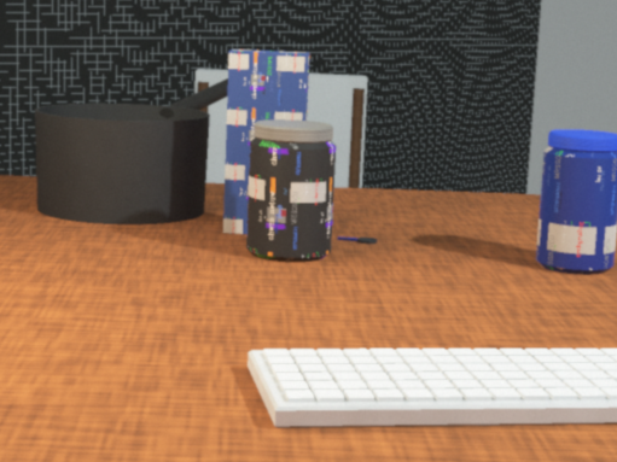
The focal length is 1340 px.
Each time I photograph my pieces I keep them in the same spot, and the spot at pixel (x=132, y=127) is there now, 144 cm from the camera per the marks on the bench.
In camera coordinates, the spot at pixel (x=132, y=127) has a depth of 144 cm.
